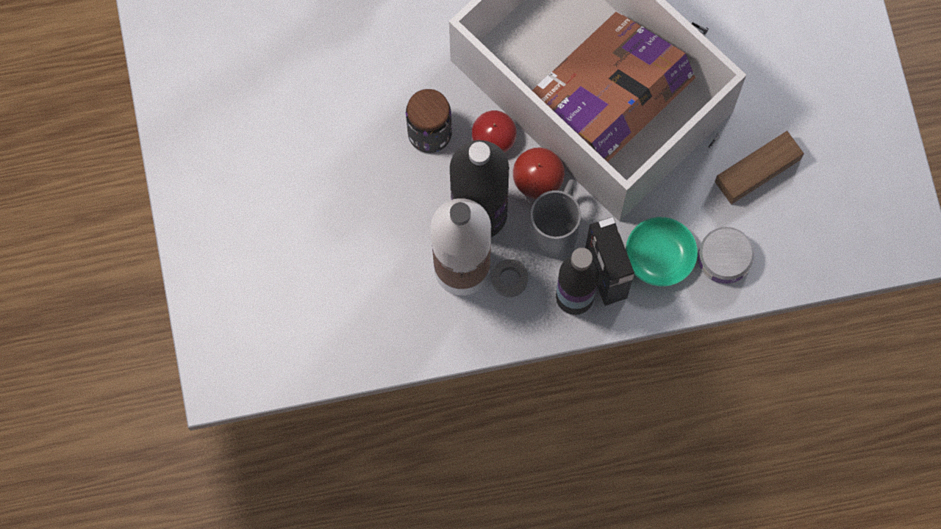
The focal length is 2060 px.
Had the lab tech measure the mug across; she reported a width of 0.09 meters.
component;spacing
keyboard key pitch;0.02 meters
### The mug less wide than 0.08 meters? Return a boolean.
false

